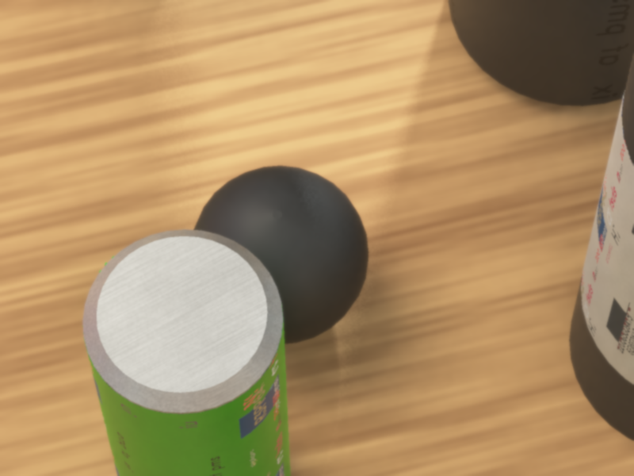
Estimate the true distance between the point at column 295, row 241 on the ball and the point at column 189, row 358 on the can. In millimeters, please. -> 110
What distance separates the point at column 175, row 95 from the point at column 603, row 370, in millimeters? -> 182
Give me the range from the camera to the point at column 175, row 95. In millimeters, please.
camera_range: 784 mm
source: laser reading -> 784
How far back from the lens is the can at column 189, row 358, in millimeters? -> 596
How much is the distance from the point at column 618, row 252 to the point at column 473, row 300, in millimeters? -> 114
